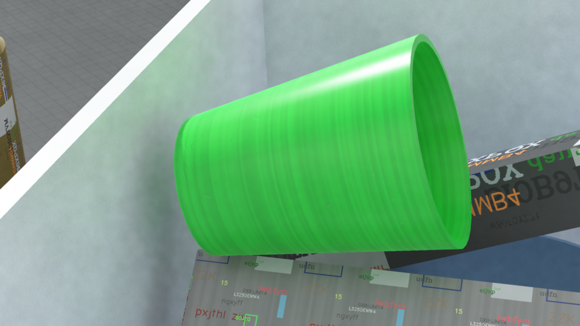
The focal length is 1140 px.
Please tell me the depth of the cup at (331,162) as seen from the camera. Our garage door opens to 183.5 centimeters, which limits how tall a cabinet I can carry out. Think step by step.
Actual size ≈ 7.2 cm
Opposite edges: (307, 75), (333, 252)
Size in pixels = √((333 - 307)² + (252 - 75)²) = 179 px
Depth = focal length · actual size / size in pixels = 1140 · 7.2 / 179 = 45.9 cm
